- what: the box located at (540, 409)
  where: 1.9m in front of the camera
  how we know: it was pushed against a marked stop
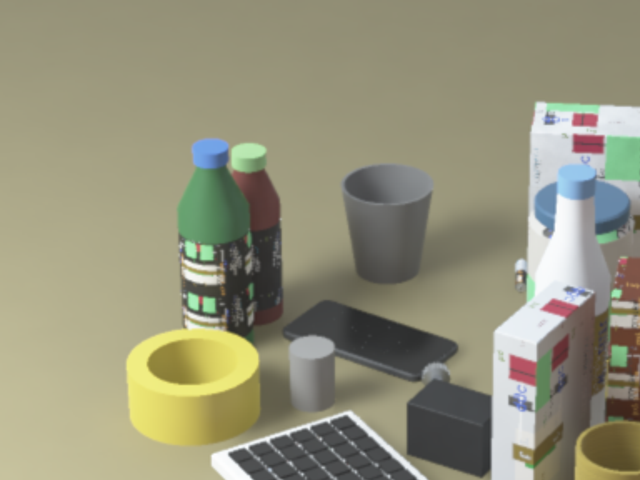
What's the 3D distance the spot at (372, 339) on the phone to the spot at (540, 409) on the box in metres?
Straight line: 0.34m.

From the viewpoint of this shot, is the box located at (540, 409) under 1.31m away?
No.

